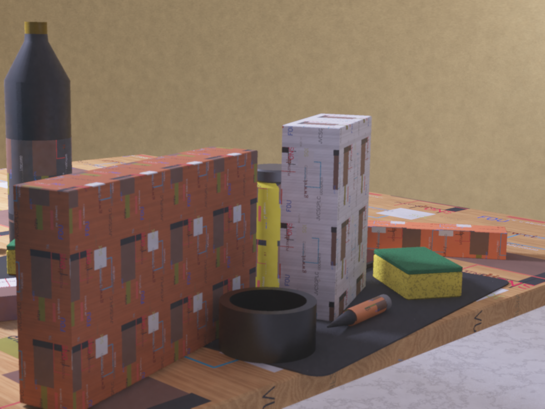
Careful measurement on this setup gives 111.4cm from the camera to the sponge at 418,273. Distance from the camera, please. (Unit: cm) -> 111.4cm
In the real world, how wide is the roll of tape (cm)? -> Around 9.3cm
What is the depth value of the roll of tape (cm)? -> Around 89.4cm
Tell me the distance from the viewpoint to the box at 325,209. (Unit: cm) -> Around 101.3cm
